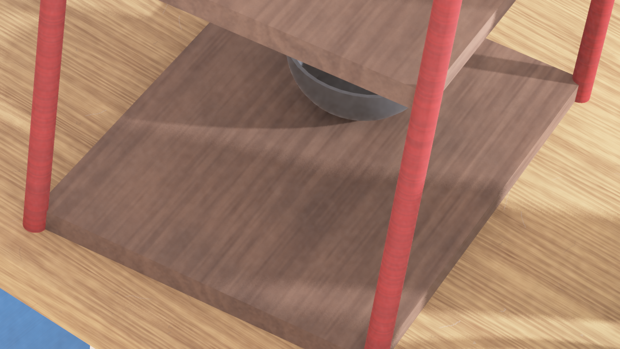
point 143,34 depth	2 m
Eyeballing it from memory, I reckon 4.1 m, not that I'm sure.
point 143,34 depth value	2 m
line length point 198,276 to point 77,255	0.08 m
